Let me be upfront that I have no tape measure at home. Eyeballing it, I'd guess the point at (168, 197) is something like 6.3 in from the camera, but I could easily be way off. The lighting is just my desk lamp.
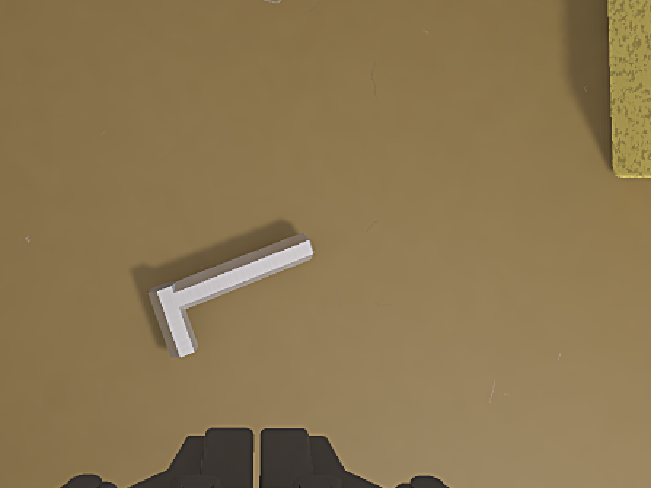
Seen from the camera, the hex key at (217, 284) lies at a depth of 9.1 in.
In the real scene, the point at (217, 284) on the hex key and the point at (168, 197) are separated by 1.1 in, point to point.
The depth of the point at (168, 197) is 9.1 in.
